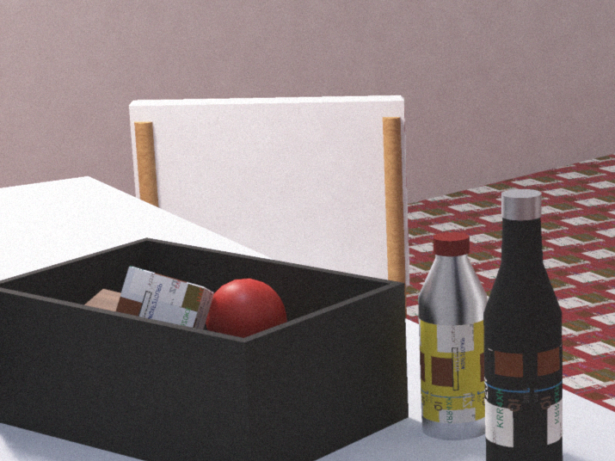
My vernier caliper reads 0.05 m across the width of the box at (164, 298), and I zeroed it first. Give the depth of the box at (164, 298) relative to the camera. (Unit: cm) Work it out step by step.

Real size: about 5.0 cm (from the question)
Endpoints: (159, 320), (171, 278)
Size in the image = sqrt((171 - 159)^2 + (320 - 278)^2) = 44 px
Focal length: about 1920 px
Distance from the camera = focal length * real size / size in the image = 1920 * 5.0 / 44 = 218.2 cm
